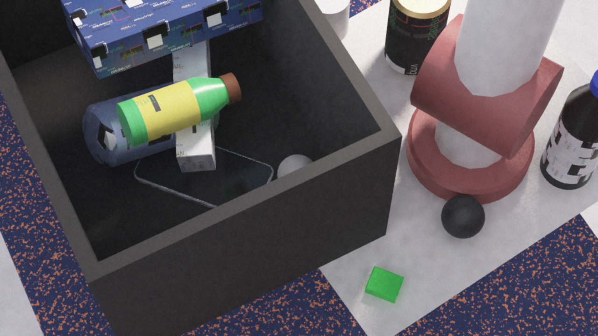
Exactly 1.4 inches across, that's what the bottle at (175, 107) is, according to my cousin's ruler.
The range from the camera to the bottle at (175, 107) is 31.2 inches.
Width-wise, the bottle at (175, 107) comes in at 1.4 inches.
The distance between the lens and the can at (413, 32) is 35 inches.
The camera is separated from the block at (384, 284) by 33.3 inches.
